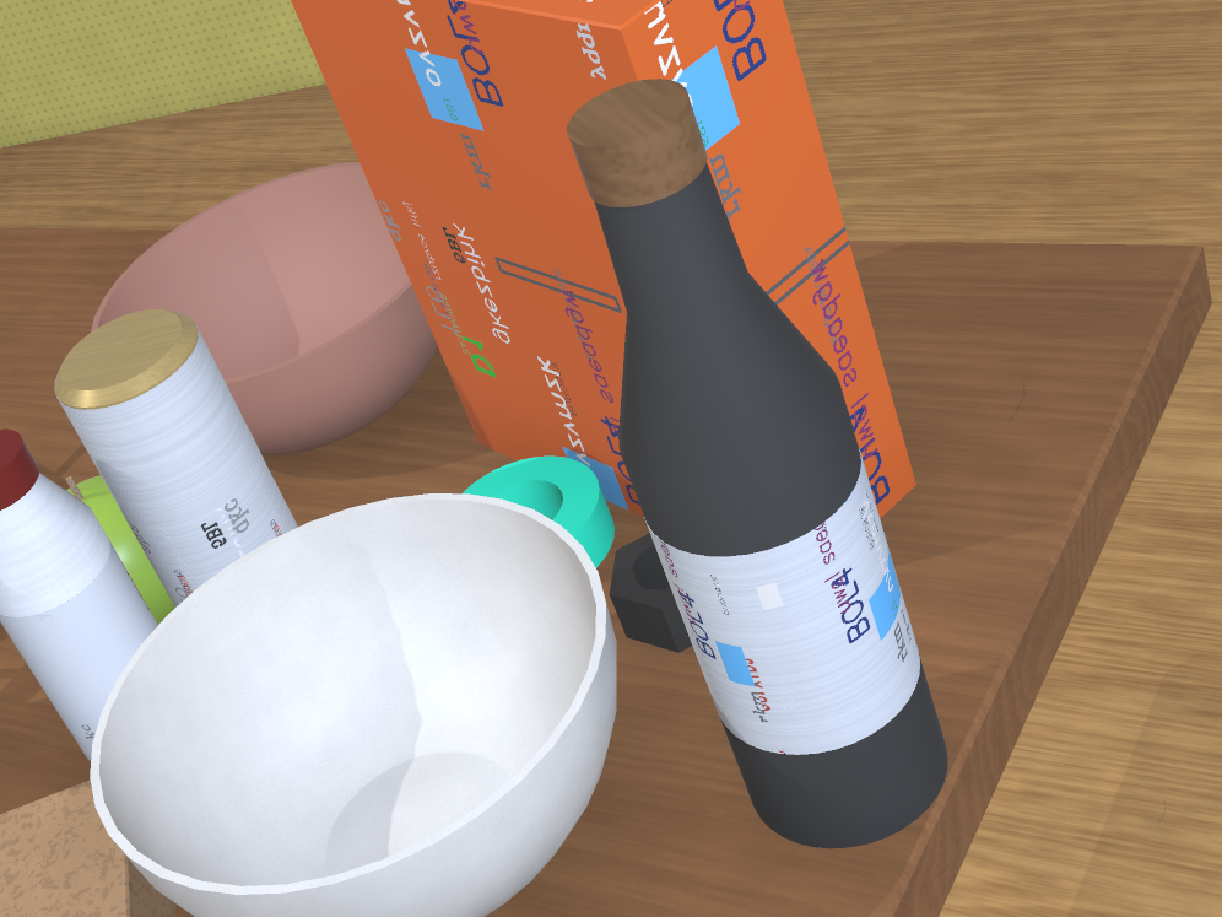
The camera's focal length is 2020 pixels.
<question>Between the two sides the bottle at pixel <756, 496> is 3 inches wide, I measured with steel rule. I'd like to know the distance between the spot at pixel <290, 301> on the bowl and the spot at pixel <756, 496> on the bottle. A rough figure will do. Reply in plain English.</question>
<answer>23 inches</answer>
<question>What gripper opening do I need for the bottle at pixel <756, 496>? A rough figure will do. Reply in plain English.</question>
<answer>According to the information above, 3 inches.</answer>
